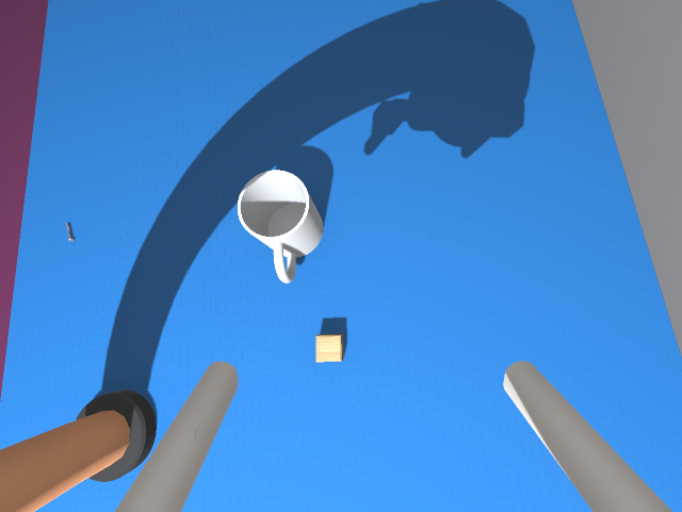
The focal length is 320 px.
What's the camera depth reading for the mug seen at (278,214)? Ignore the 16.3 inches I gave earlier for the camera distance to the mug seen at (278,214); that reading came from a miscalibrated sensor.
15.6 inches
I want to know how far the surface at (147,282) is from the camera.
15.8 inches
